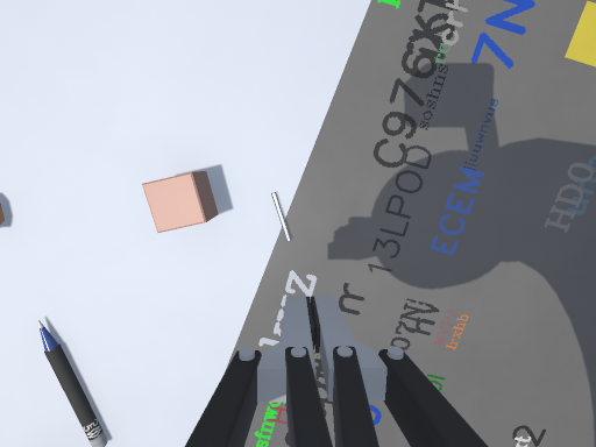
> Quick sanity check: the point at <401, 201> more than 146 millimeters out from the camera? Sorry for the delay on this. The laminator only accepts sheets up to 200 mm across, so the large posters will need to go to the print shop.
yes
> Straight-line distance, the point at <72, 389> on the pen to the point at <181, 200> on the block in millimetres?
161
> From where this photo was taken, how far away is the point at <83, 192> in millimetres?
189
